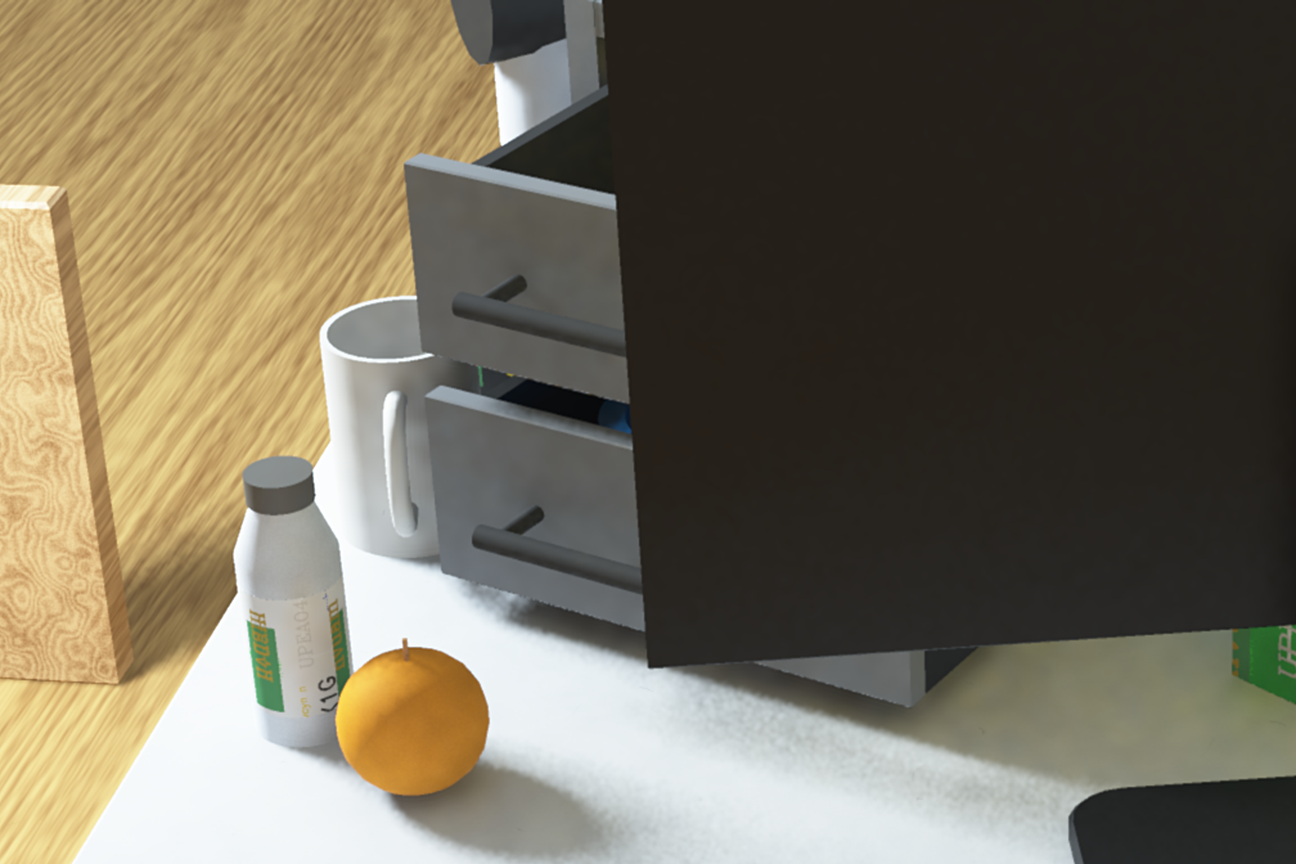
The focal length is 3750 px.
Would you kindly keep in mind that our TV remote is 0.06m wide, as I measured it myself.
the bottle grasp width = 0.04m
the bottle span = 0.13m
